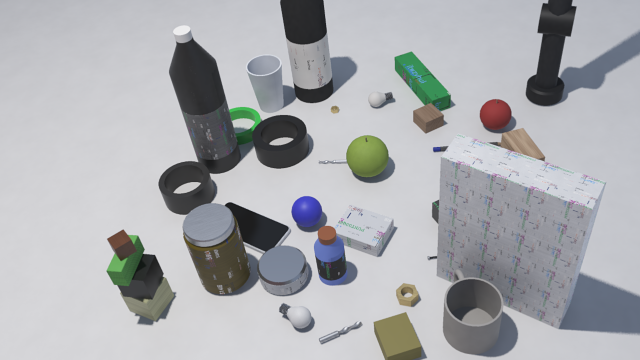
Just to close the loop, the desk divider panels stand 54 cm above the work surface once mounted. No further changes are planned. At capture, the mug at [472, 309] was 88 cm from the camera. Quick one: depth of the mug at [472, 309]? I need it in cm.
88 cm
